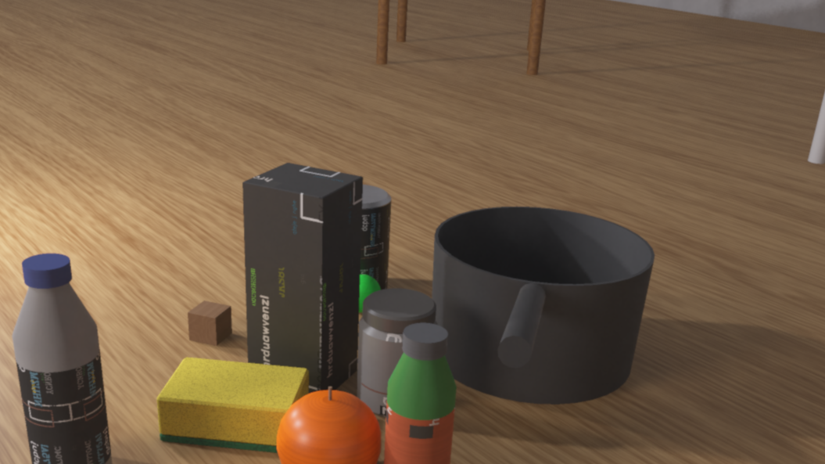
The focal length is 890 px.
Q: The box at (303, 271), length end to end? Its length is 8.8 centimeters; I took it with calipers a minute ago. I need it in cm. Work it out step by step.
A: Actual size ≈ 8.8 cm, as given
There's nothing to calculate: the length is 8.8 cm.
